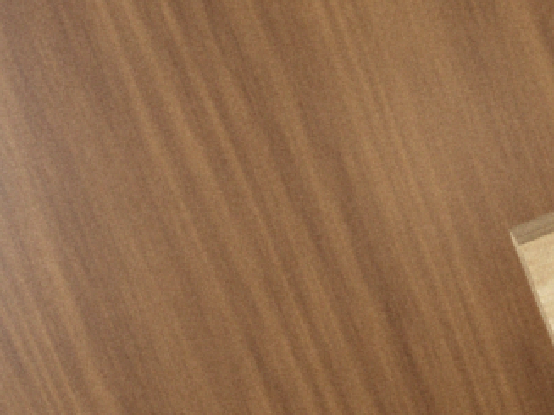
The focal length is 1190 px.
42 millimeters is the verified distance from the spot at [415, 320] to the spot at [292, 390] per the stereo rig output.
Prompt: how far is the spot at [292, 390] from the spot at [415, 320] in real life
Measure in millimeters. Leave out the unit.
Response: 42

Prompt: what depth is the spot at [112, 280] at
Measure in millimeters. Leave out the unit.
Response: 350

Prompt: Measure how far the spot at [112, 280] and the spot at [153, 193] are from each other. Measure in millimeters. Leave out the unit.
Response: 28

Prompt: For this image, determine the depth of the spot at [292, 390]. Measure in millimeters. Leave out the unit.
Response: 347

